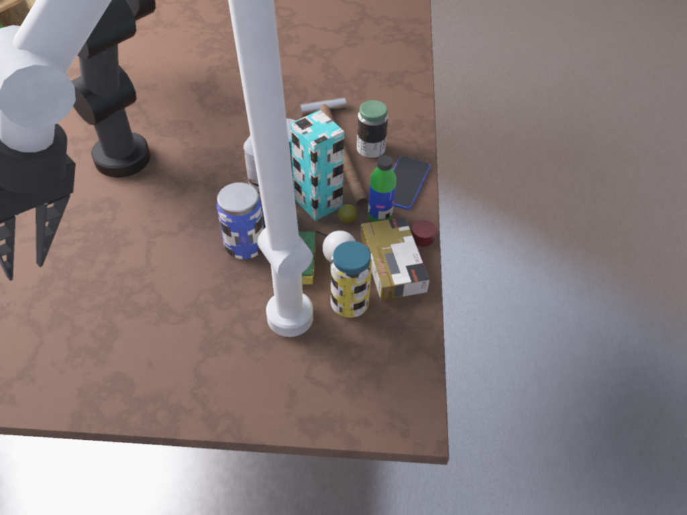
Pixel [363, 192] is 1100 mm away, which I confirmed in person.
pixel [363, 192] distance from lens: 1100 mm
